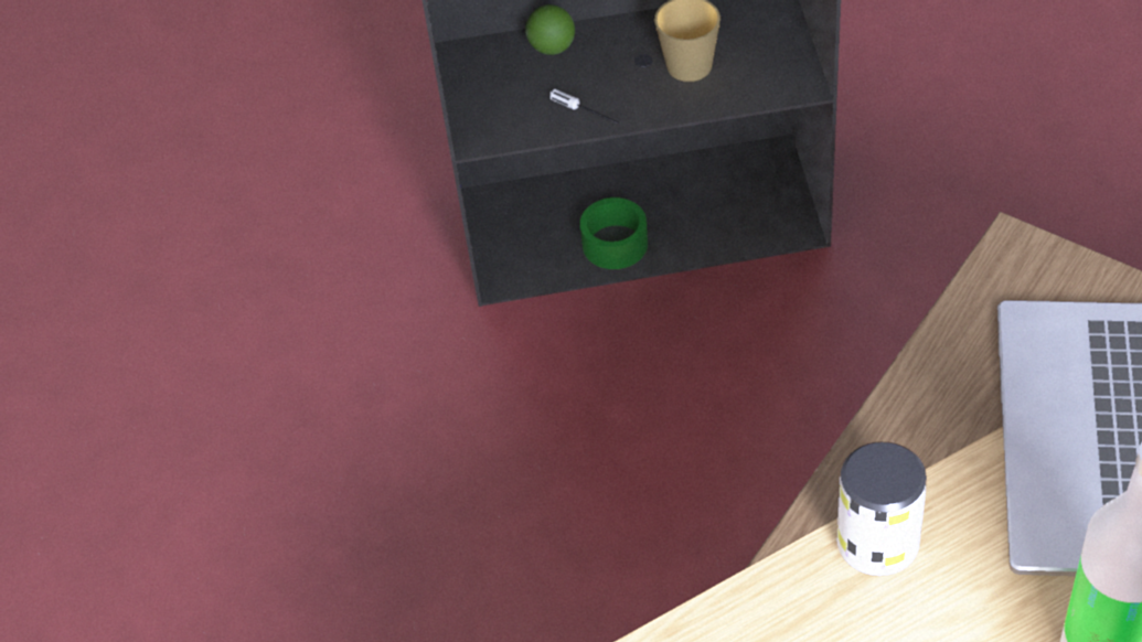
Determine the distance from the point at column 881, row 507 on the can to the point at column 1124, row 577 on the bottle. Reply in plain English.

Roughly 23 cm.

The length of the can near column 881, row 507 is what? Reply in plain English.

13 cm end to end.

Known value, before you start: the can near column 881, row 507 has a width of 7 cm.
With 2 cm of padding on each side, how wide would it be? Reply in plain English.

It works out to 11 cm.

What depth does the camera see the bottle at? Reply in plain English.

That's 149 cm.

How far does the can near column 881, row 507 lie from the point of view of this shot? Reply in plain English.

Depth: 162 cm.

